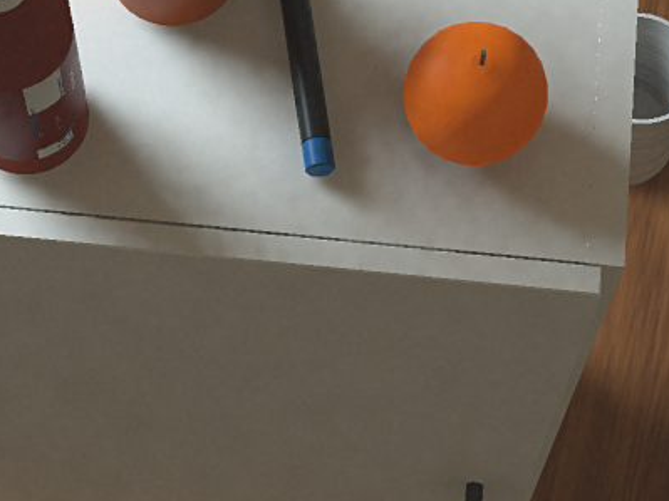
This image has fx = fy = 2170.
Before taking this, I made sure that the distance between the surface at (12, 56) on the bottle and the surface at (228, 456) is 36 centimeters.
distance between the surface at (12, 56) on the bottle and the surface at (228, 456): 36 centimeters
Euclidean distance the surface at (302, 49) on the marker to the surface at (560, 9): 10.6 centimeters
